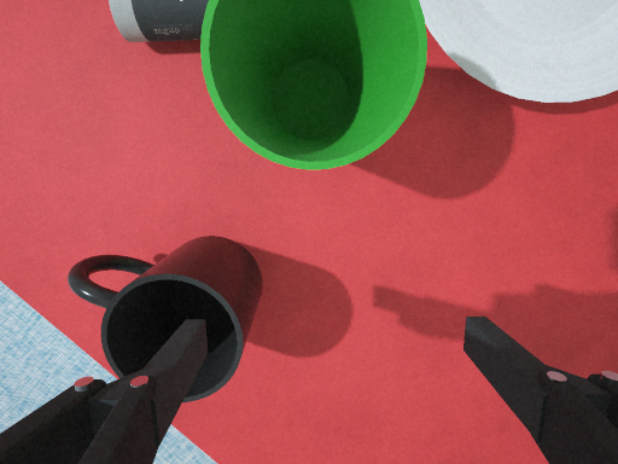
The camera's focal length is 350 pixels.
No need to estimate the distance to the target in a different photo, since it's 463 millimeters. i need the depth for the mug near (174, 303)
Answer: 259 millimeters.
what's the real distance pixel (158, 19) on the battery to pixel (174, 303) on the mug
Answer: 182 millimeters.
